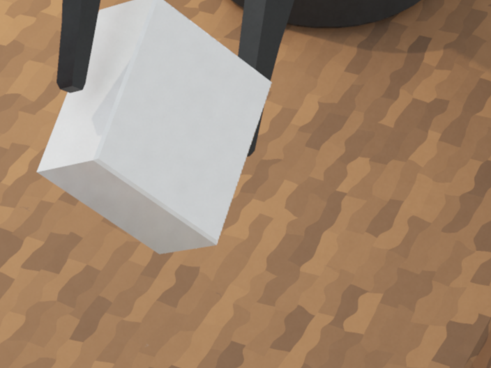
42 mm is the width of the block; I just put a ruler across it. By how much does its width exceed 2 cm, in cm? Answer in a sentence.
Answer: That comes to 2.2 cm.
